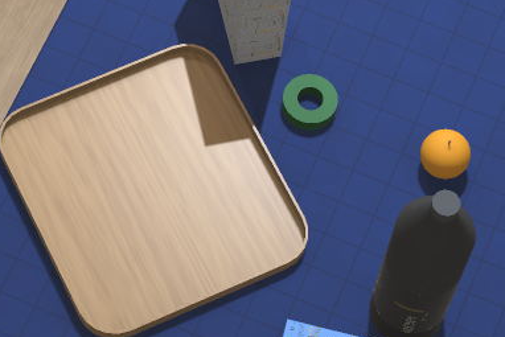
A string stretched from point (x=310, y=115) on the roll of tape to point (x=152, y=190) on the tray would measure 0.2 metres.
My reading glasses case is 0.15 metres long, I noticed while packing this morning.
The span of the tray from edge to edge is 0.3 metres.
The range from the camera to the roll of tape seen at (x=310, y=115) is 2.6 metres.
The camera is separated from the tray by 2.6 metres.
